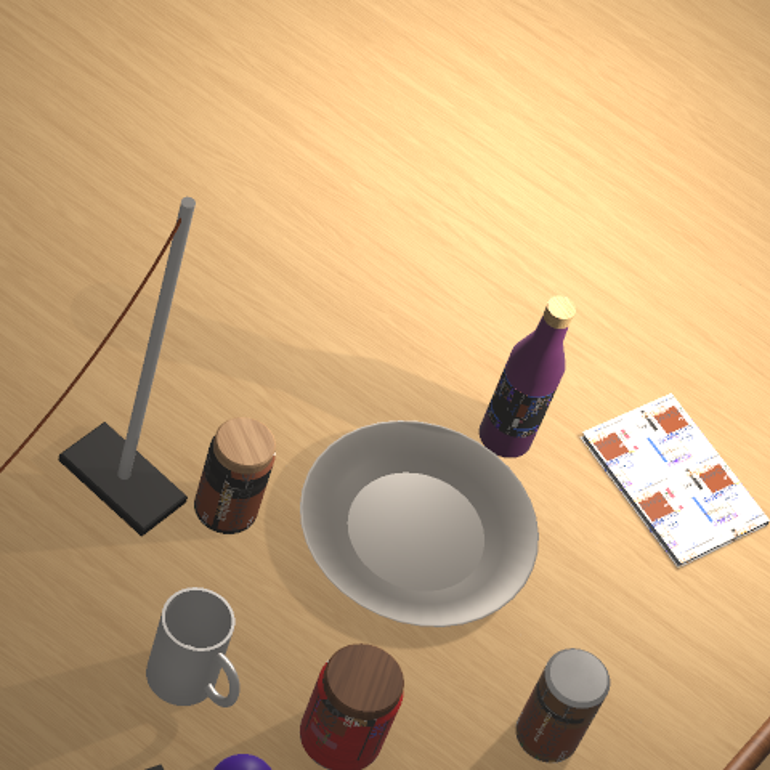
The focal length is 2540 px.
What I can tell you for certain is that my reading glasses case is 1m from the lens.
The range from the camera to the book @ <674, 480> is 2.78m.
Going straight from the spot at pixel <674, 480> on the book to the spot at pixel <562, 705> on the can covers 0.41m.
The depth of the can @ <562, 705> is 2.45m.
